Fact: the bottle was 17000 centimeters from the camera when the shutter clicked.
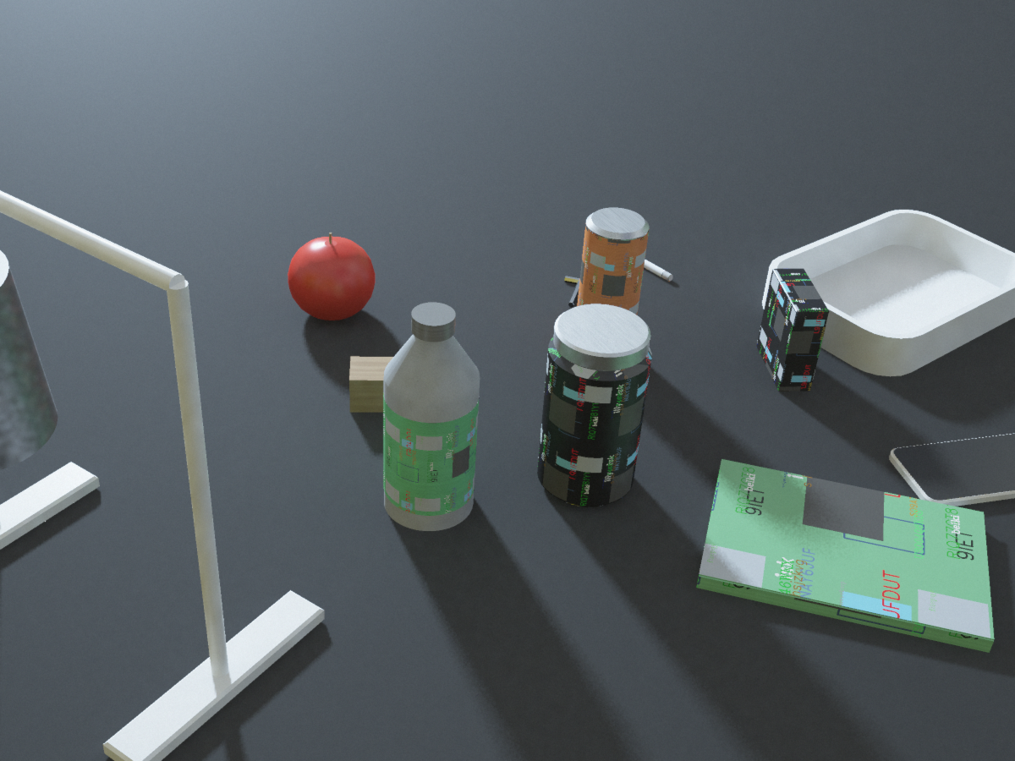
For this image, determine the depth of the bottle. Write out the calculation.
17000 centimeters can't be right, so I'll go by the picture.
Physical size ≈ 6.5 cm
Endpoints: (384, 416), (477, 416)
Apparent size = 477 − 384 = 93 px
Focal length ≈ 1240 px
Distance = focal length × physical size / apparent size = 1240 × 6.5 / 93 = 86.7 cm
